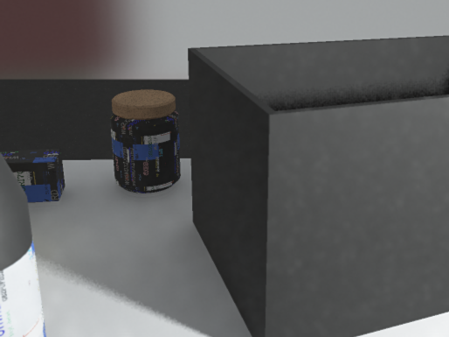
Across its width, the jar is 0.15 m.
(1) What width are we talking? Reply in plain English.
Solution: Width-wise, the jar comes in at 0.15 m.
